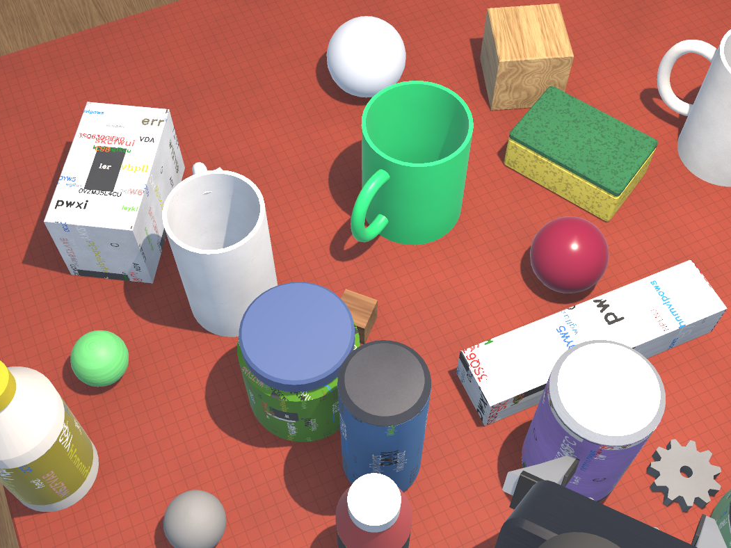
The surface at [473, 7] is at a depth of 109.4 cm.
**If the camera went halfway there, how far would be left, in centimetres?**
54.7

